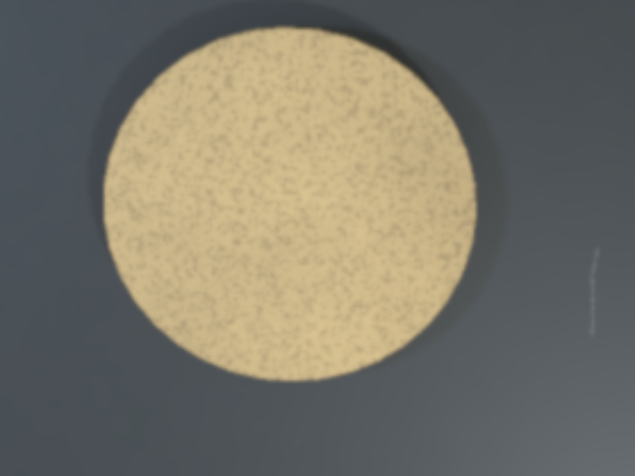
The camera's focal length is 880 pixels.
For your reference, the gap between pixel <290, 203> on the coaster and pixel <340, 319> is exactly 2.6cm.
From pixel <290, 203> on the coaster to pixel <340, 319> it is 2.6cm.
